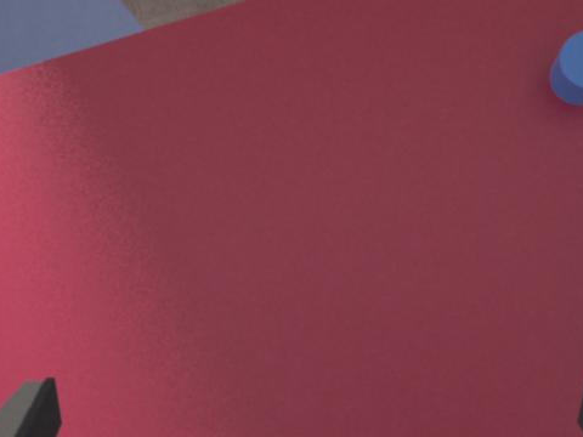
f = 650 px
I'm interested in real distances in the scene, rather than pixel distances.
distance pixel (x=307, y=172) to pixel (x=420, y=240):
6.1 cm
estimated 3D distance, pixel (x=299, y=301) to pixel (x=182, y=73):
12.9 cm
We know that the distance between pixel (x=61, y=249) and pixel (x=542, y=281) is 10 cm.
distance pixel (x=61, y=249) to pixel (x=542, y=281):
10 cm
